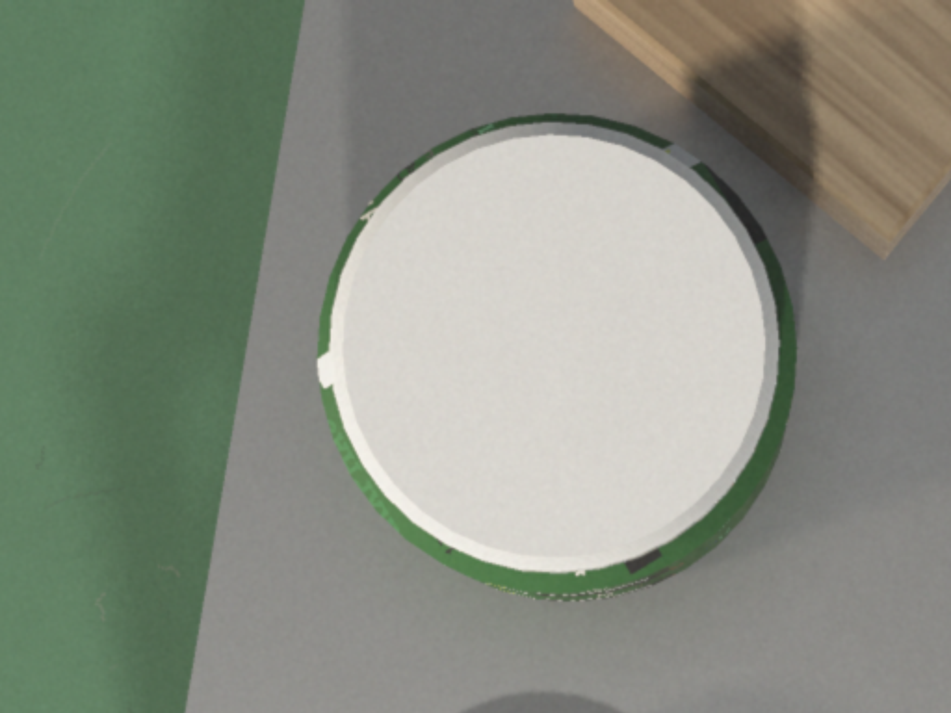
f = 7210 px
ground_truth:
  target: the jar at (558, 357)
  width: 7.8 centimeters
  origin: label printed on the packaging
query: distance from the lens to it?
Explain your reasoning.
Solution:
Real size = 7.8 cm (your figure)
Opposite edges: (326, 297), (787, 413)
Apparent size = √((787 - 326)² + (413 - 297)²) = 475 px
Depth = focal length · real size / apparent size = 7210 · 7.8 / 475 = 118.4 cm
